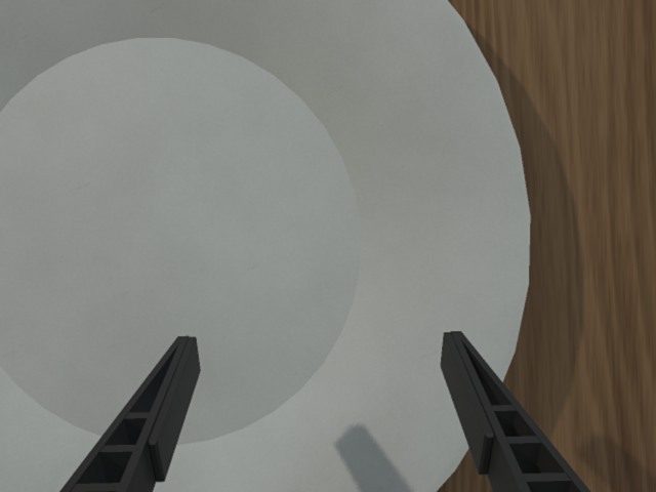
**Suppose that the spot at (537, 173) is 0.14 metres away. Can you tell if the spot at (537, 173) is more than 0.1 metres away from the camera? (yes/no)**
yes

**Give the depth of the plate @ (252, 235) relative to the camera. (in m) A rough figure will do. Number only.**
0.14

